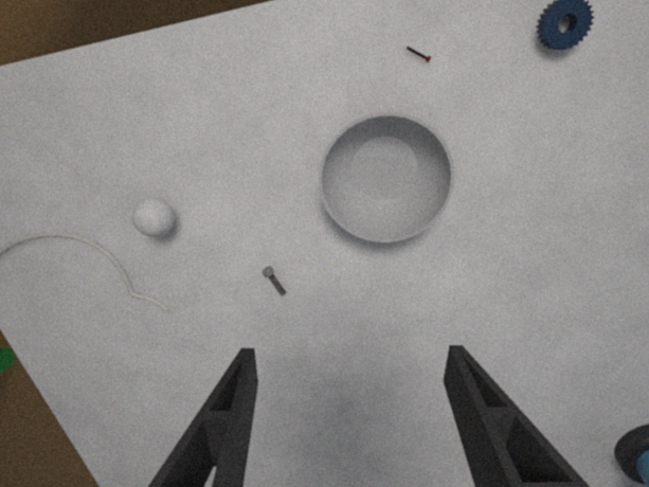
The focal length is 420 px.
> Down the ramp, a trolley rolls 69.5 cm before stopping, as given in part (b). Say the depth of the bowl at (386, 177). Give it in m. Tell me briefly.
0.395 m or so.
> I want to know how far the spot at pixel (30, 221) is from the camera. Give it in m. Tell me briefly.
0.463 m.
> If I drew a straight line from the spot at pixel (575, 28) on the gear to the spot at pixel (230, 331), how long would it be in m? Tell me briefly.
Estimated: 0.448 m.
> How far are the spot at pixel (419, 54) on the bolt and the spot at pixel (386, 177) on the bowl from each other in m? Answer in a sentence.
They're about 0.108 m apart.
